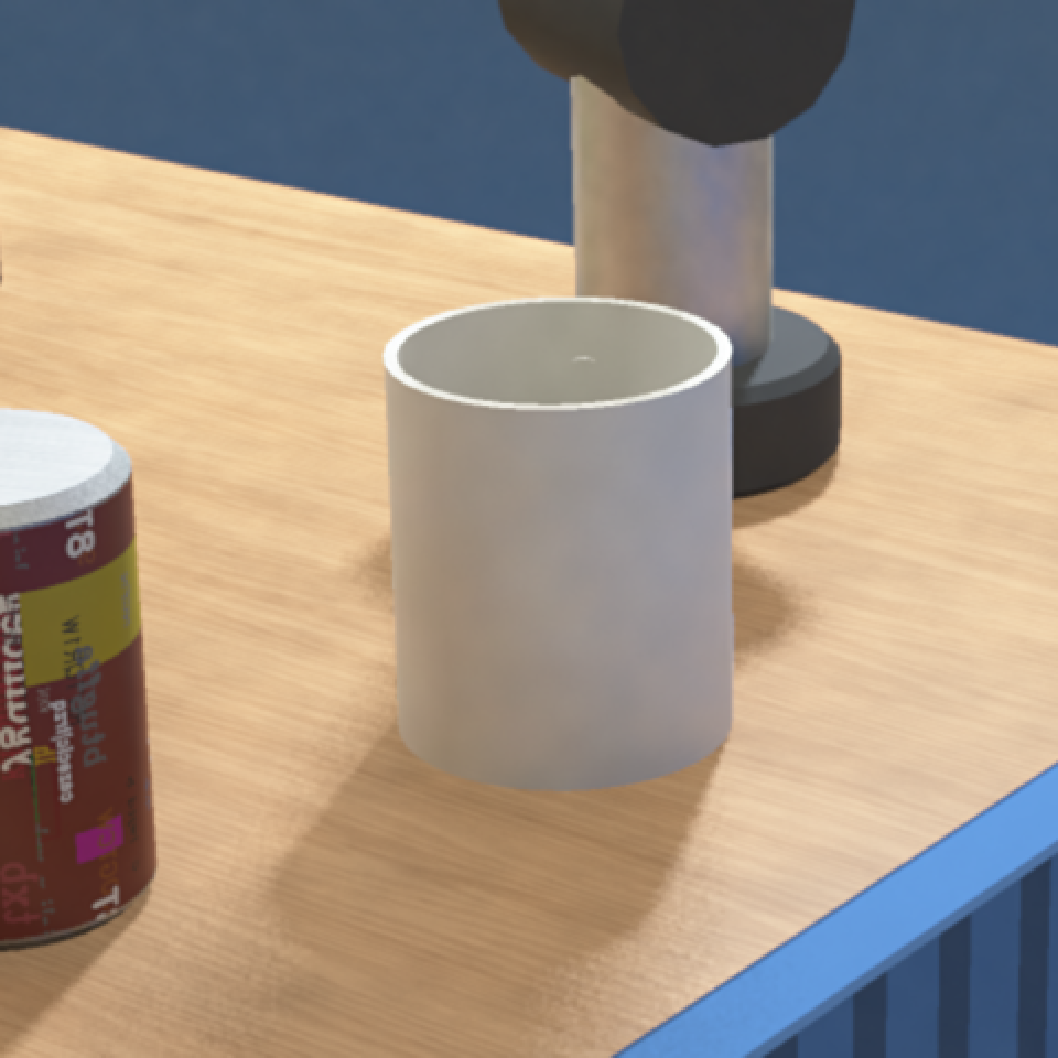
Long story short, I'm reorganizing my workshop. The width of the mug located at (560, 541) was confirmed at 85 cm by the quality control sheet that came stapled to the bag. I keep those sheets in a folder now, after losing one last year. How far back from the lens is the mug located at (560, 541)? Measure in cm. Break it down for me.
85 cm can't be right, so I'll go by the picture.
Actual size ≈ 8.5 cm
Endpoints: (391, 544), (730, 544)
Apparent size = 730 - 391 = 339 px
Focal length ≈ 3950 px
Depth = focal length · actual size / apparent size = 3950 · 8.5 / 339 = 99.0 cm
